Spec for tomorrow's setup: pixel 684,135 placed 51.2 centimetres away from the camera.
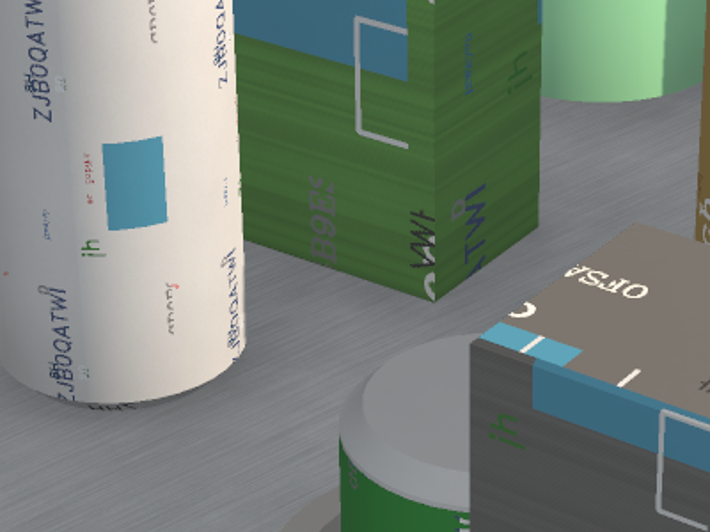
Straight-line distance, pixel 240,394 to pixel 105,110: 9.6 centimetres.
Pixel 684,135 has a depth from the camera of 82.4 centimetres.
